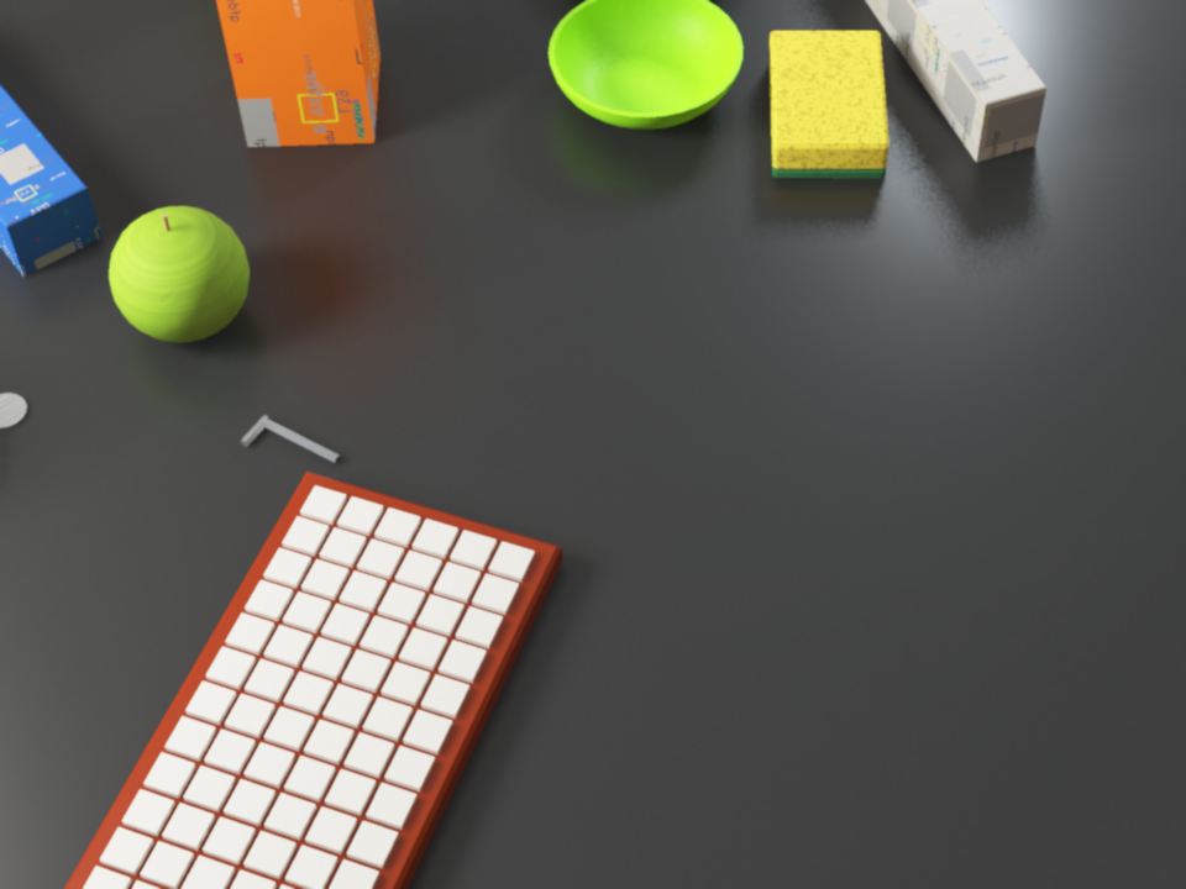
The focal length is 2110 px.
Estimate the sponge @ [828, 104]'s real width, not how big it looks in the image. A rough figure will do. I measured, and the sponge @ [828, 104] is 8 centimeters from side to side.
8 centimeters.

